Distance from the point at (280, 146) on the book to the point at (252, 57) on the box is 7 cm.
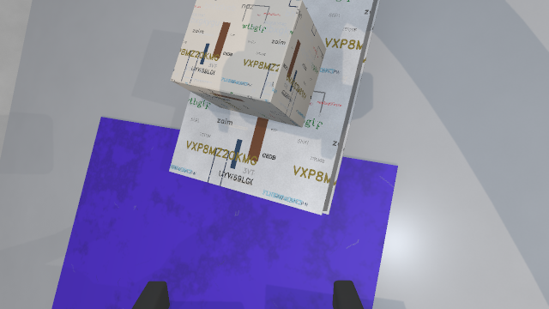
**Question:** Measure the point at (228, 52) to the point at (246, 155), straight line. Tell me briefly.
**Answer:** Straight line: 7.8 cm.

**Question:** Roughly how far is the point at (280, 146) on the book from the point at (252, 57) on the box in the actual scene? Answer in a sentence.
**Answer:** It's 7 cm, as stated.

